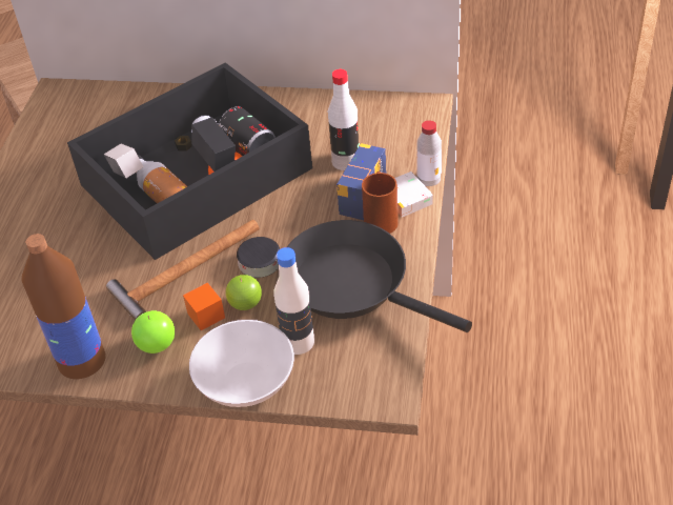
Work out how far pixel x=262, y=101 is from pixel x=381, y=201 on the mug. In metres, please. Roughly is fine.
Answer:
It's about 0.4 m.
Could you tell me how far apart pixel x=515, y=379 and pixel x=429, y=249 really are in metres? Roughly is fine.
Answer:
It's about 0.8 m.
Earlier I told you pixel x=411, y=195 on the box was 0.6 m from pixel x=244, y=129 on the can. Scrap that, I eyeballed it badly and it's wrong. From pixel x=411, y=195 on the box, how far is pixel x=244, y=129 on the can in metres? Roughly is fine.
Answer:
Around 0.4 m.
